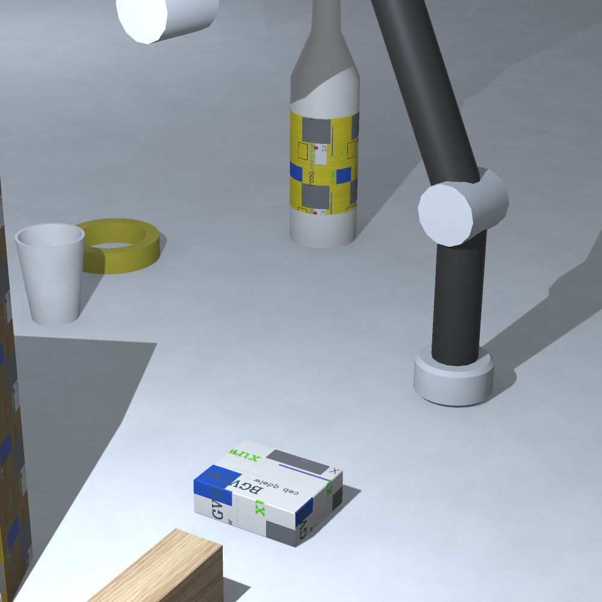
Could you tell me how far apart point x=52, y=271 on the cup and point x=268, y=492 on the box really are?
404 millimeters.

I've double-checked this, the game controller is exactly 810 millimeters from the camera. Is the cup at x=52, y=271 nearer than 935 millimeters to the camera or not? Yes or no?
No.

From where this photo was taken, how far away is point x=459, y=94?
2111 millimeters.

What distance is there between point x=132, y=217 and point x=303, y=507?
698 millimeters.

